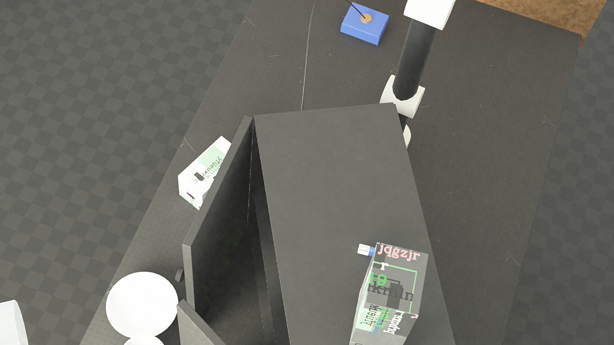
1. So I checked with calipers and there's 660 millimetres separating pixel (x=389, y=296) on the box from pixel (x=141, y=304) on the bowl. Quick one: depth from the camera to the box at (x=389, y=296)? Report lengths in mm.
Approximately 1092 millimetres.
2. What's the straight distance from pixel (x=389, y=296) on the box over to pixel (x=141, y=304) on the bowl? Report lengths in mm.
660 millimetres.
